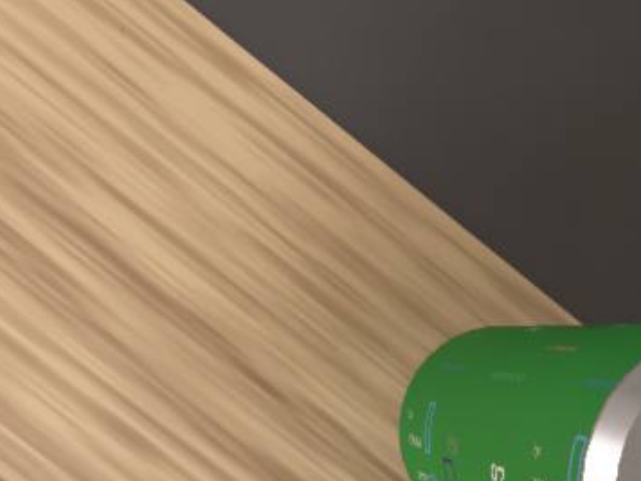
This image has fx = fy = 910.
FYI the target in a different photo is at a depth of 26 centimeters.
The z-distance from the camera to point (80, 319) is 27.3 centimeters.
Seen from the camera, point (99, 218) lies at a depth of 27.8 centimeters.
